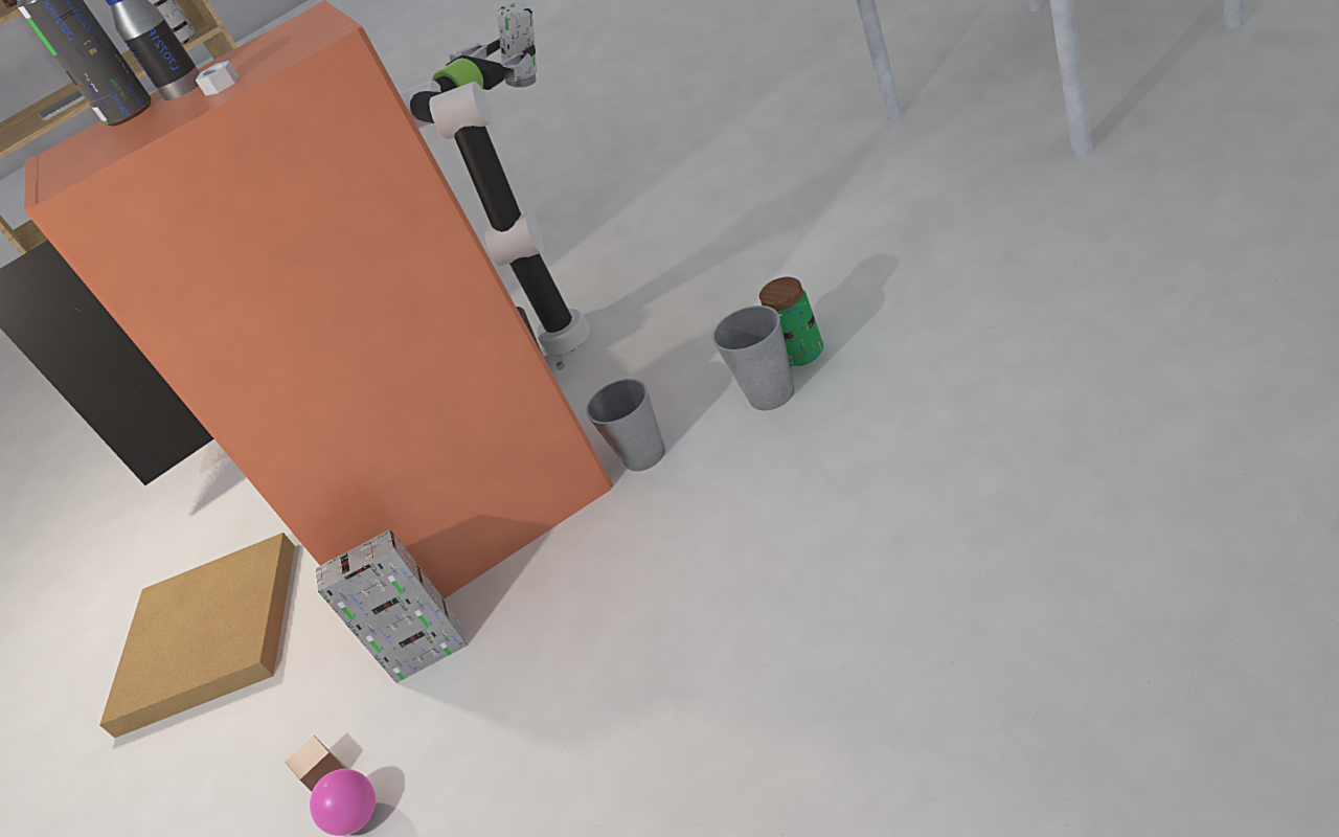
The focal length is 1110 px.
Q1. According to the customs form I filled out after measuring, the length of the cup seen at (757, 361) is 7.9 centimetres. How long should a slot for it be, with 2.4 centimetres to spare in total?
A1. 10.3 centimetres

